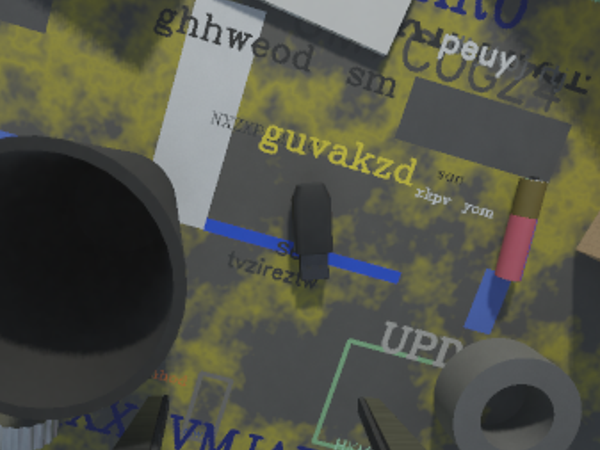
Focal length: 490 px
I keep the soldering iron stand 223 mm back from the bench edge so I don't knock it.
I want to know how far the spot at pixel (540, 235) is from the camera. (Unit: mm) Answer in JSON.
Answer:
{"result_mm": 236}
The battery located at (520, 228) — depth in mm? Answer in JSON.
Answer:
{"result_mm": 222}
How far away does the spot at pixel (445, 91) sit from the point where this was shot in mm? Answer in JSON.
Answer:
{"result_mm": 214}
